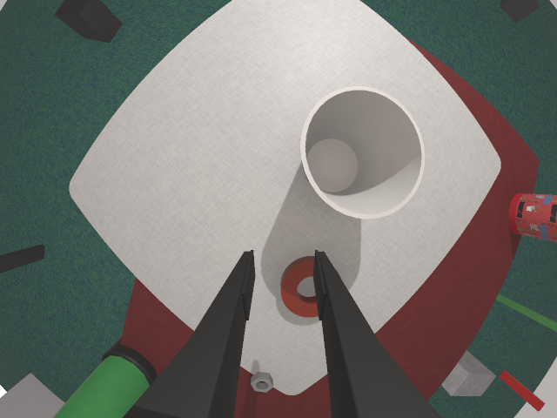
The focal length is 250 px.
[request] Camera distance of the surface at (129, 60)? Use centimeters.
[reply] 108.7cm
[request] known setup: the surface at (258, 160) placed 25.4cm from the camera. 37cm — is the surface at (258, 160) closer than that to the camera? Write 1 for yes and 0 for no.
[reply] 1
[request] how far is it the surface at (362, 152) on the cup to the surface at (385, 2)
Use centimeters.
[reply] 162.7cm
